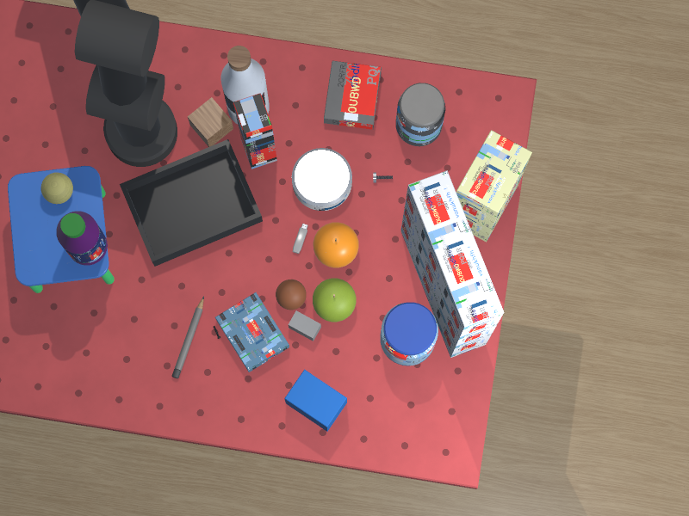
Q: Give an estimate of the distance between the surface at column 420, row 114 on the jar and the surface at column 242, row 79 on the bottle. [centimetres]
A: 25 centimeters.
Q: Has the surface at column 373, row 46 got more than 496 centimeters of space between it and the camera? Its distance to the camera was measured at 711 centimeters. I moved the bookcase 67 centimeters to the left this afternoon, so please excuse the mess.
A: Yes.
